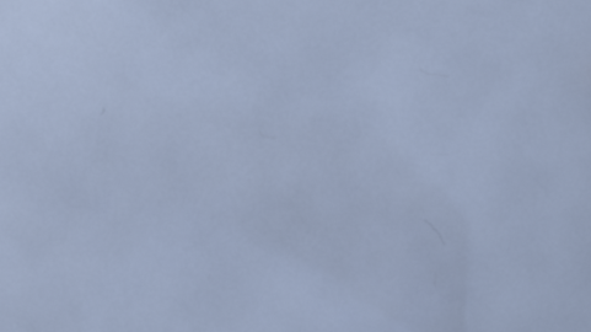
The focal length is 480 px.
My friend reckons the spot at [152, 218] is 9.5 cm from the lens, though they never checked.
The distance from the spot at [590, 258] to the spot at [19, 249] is 15.3 cm.
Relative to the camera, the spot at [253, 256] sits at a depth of 13 cm.
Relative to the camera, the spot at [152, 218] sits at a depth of 13 cm.
